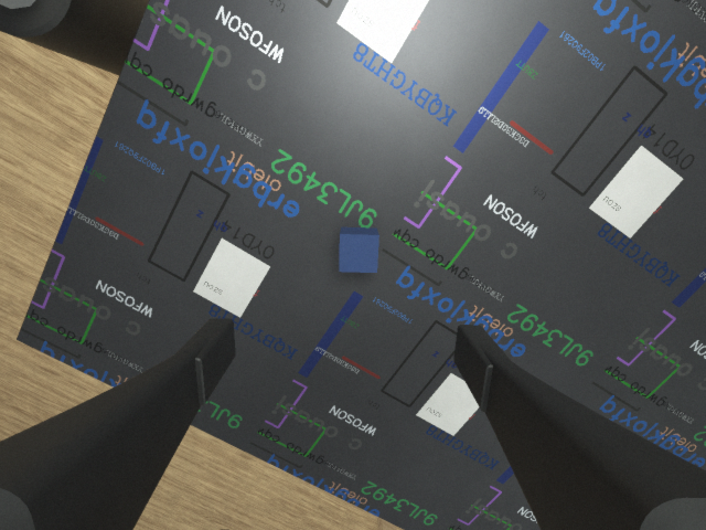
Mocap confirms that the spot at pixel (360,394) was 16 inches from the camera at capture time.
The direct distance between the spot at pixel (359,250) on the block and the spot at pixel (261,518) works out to 73.4 inches.
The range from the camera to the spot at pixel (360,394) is 16 inches.
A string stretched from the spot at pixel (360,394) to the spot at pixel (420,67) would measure 13.9 inches.
